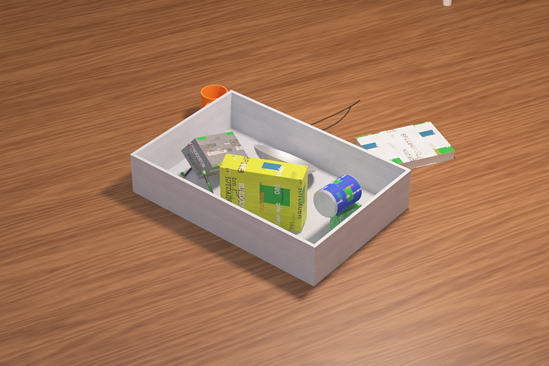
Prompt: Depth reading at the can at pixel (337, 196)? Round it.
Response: 3.1 meters.

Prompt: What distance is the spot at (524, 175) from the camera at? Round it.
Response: 3.5 meters.

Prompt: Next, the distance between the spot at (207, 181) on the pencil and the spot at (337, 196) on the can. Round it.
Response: 0.4 meters.

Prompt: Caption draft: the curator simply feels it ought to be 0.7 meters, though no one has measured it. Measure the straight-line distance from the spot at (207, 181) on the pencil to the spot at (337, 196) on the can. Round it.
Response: 0.4 meters.

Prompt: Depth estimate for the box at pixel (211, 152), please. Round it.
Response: 3.3 meters.

